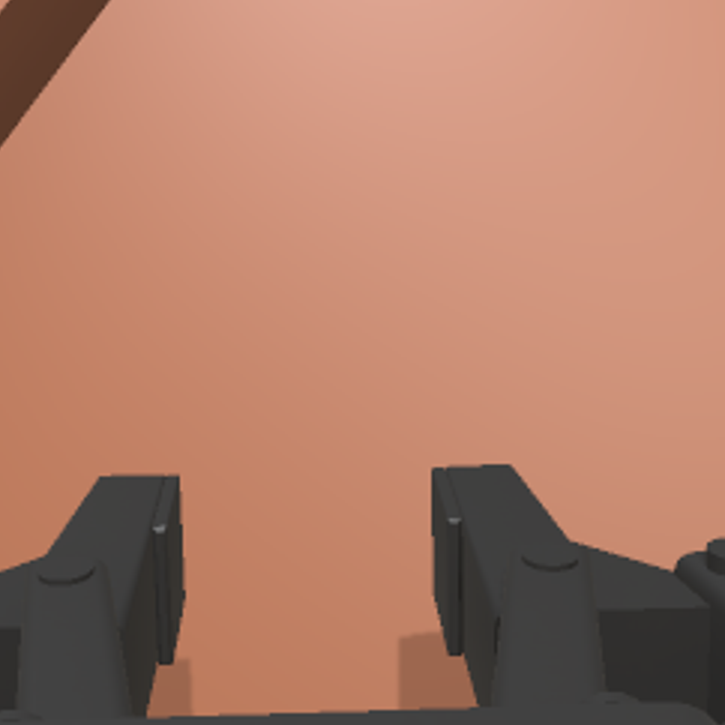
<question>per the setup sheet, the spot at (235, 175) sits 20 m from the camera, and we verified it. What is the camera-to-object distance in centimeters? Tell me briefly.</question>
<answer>It looks closer to 20 cm, so I'd double-check that 20 m.</answer>
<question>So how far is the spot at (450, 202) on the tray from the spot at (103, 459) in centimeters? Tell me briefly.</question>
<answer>The distance is about 6.4 cm.</answer>
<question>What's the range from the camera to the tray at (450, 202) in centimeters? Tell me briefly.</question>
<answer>The tray at (450, 202) sits about 19.3 cm away.</answer>
